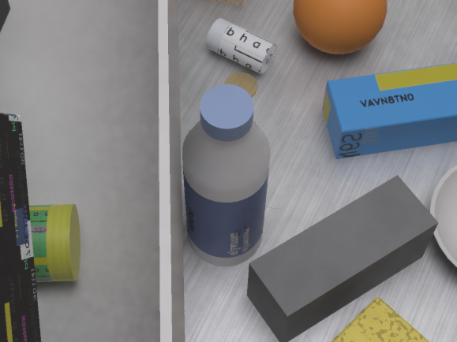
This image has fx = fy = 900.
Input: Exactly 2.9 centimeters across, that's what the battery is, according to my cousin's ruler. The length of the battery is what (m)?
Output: 0.063 meters
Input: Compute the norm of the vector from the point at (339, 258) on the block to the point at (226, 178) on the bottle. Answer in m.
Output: 0.116 meters
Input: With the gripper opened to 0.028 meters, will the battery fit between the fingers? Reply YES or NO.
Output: NO
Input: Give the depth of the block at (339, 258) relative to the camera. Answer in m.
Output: 0.66 meters
